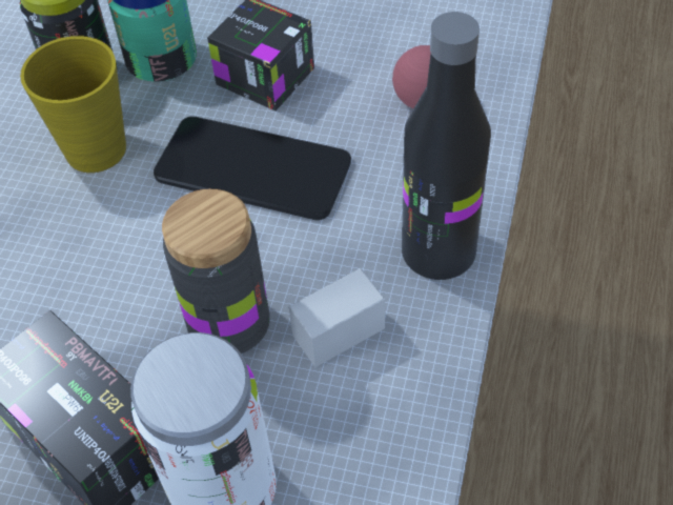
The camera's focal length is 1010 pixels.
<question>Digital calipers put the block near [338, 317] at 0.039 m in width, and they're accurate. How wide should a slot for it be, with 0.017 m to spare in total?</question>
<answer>That would be 0.056 m.</answer>
